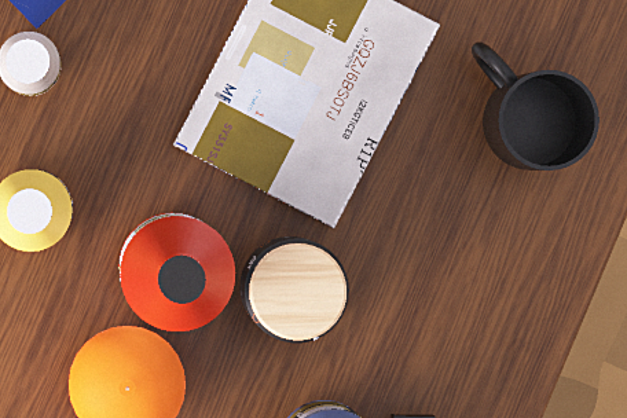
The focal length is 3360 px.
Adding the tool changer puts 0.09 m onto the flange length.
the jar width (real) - 0.08 m
